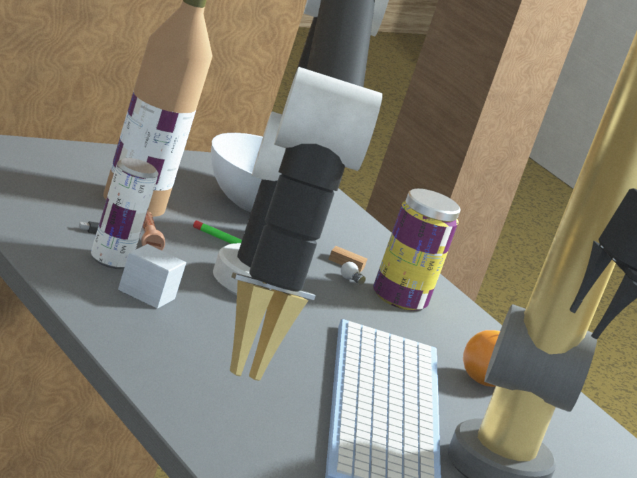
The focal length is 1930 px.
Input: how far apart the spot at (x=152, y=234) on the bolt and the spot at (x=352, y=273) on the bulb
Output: 0.3 metres
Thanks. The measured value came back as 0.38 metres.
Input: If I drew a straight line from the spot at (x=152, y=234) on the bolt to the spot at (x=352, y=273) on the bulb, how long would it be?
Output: 0.38 metres
